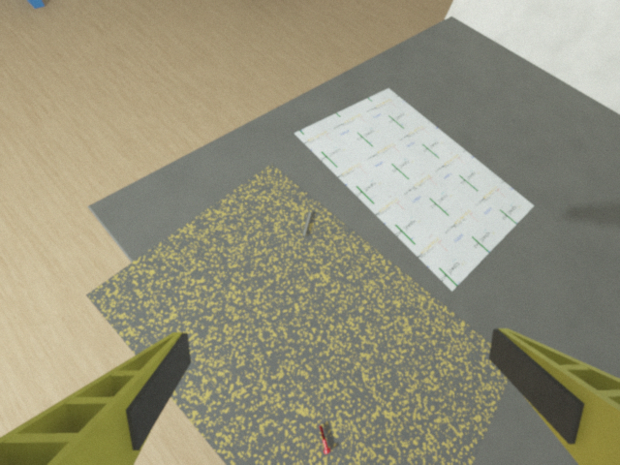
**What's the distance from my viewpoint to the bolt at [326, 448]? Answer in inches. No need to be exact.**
10

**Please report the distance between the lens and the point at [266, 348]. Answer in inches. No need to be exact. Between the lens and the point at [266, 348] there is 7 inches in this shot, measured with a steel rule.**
7

